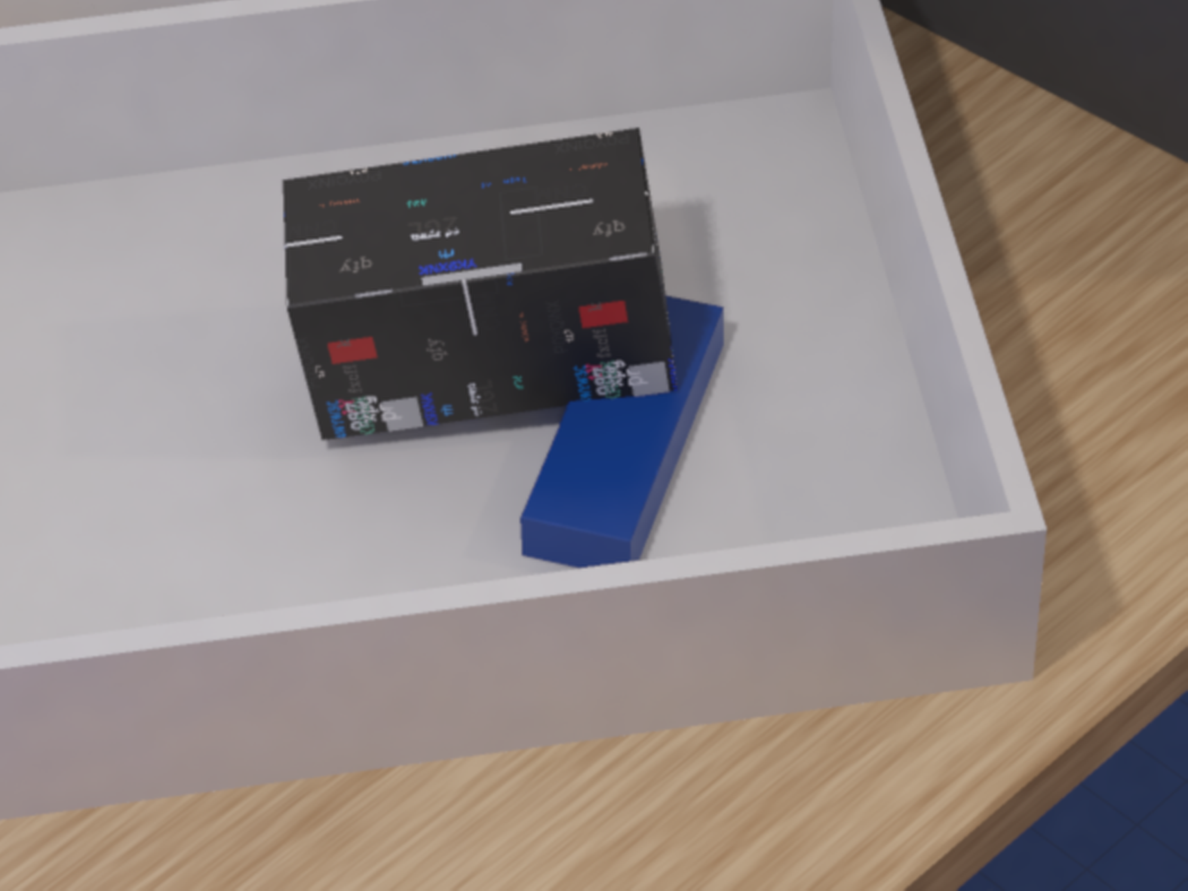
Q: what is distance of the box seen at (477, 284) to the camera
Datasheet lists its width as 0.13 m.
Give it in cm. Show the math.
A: True span: about 13.0 cm (from the question)
Edge pixels: (287, 311), (659, 258)
Apparent span = sqrt((659 - 287)^2 + (311 - 258)^2) = 376 px
Focal length: about 3910 px
Depth = focal length * true span / apparent span = 3910 * 13.0 / 376 = 135.2 cm
